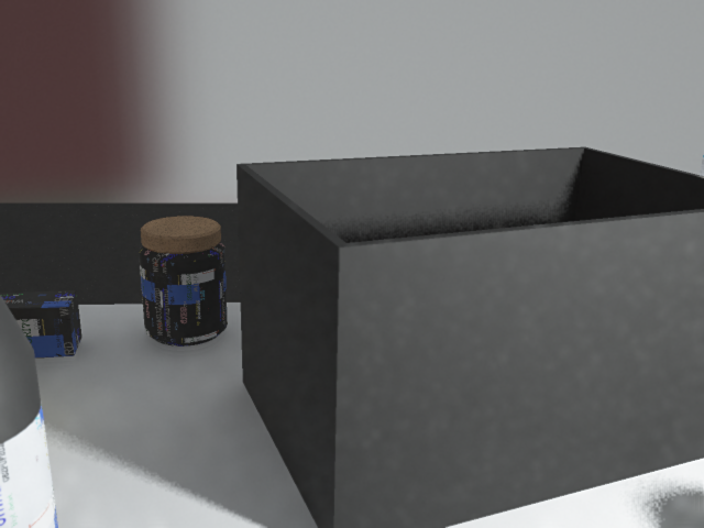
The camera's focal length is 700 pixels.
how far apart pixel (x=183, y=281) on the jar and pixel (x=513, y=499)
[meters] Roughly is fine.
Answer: 0.31 m
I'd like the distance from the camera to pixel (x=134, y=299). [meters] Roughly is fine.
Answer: 3.17 m
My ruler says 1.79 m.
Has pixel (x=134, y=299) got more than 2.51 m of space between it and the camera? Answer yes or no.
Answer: No
